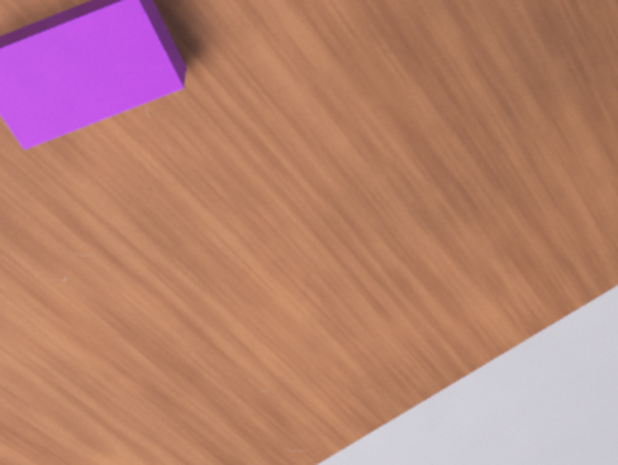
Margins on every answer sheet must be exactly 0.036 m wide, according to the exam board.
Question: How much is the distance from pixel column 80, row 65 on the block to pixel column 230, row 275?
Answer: Around 0.081 m

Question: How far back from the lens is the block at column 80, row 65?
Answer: Around 0.179 m

